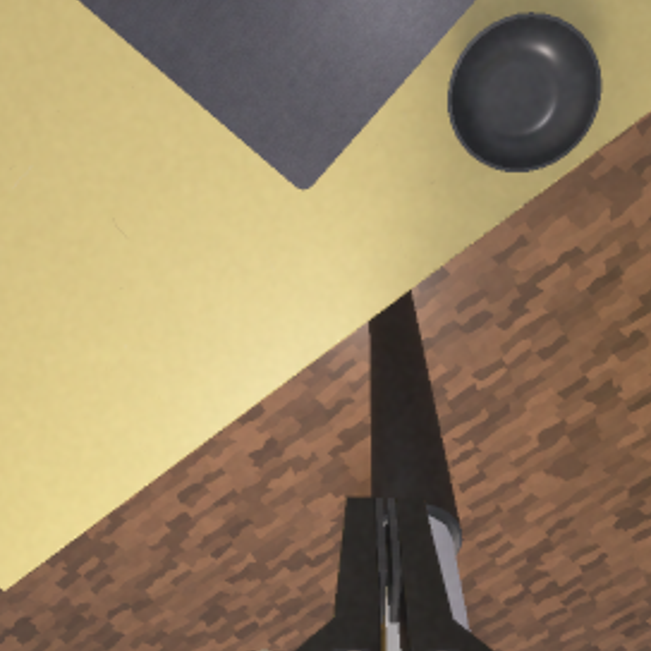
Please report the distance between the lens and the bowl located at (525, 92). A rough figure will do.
15 in.

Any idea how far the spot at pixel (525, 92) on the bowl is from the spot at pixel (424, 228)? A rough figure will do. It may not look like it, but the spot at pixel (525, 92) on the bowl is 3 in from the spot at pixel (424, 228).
3 in.

